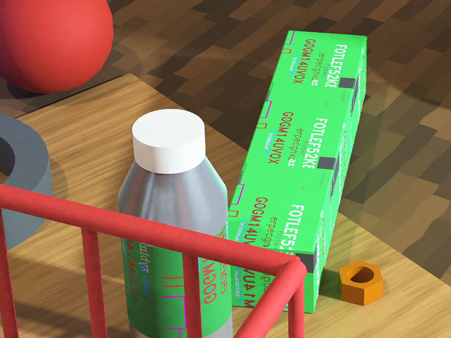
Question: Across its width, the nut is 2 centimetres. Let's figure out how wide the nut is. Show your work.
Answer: Actual span = 2.0 cm (your figure)
No estimate is needed, so the answer is 2.0 cm.
